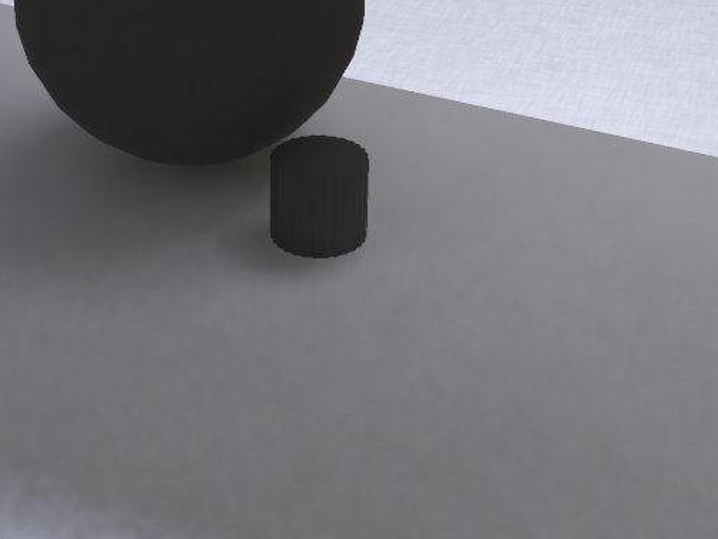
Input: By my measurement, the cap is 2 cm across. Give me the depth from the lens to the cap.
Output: 36 cm
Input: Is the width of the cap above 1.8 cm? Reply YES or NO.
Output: YES
